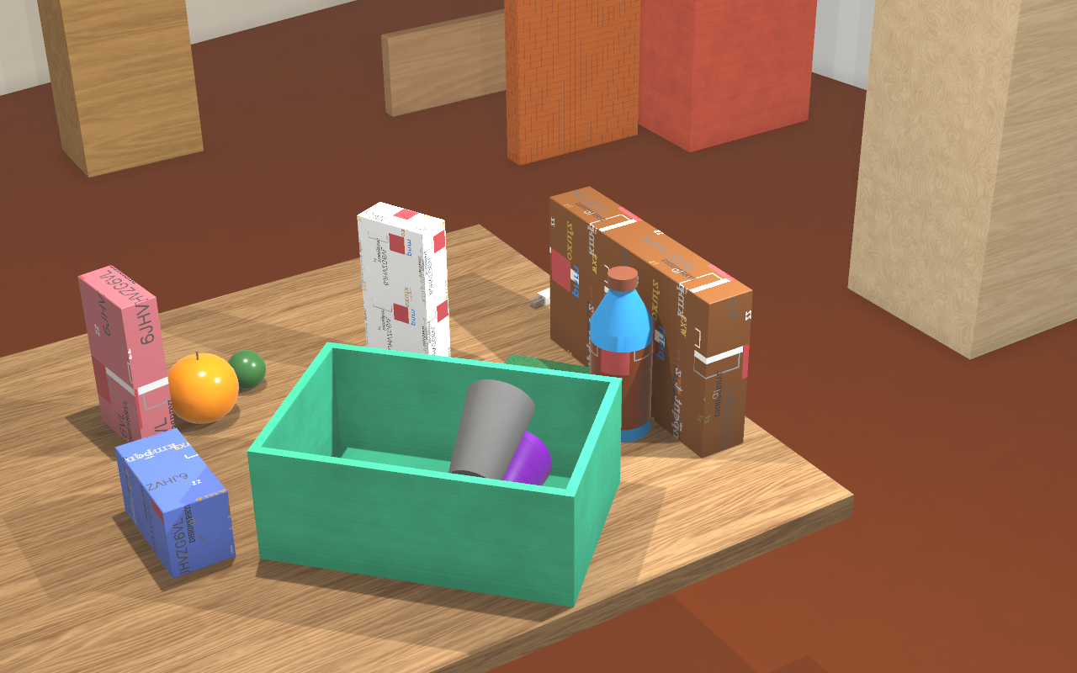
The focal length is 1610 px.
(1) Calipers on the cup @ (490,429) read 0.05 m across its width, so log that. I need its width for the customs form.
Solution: 0.05 m
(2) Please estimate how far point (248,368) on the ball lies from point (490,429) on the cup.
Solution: approximately 0.33 m
